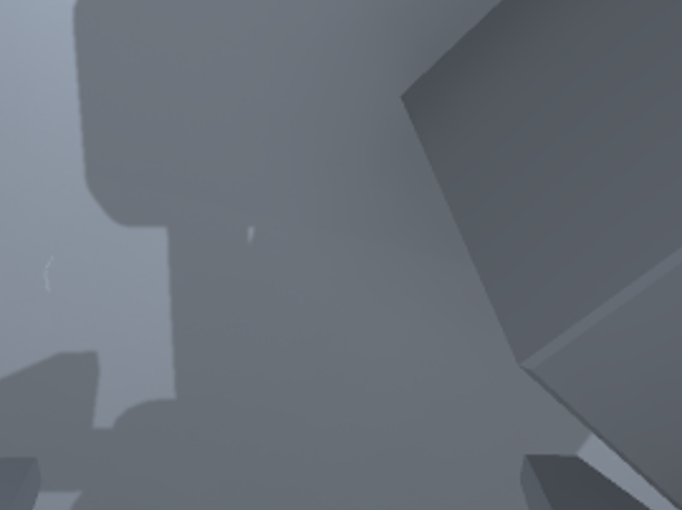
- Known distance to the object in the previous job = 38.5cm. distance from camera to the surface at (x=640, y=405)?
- 8.4cm
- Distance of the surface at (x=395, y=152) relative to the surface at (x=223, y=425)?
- 8.6cm
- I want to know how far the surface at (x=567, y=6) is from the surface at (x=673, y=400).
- 7.2cm
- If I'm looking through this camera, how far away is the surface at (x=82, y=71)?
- 15.4cm
